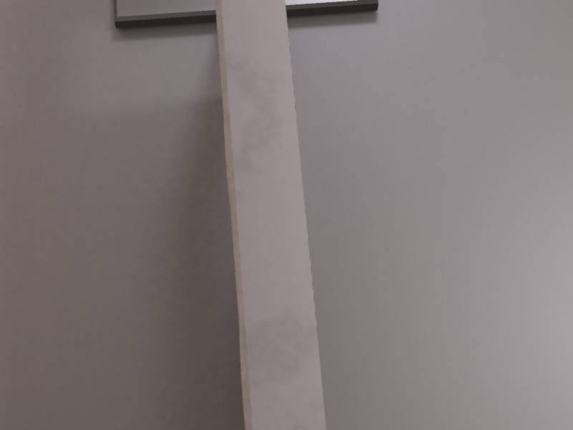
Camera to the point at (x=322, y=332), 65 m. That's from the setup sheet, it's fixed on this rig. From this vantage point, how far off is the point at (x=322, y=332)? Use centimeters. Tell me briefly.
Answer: It looks closer to 65.4 cm, so I'd double-check that 65 m.
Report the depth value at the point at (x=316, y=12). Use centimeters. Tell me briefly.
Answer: Looks like 72.6 cm.
